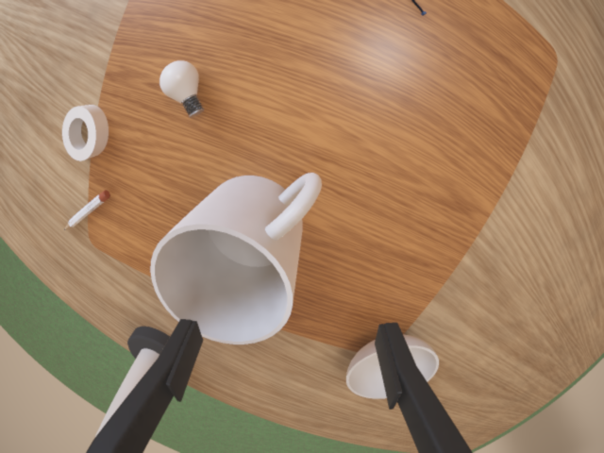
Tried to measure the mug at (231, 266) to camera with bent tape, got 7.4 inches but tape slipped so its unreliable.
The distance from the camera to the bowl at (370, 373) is 12.1 inches.
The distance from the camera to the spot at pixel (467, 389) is 13.9 inches.
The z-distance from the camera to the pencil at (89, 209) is 9.3 inches.
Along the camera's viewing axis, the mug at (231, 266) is 9.7 inches out.
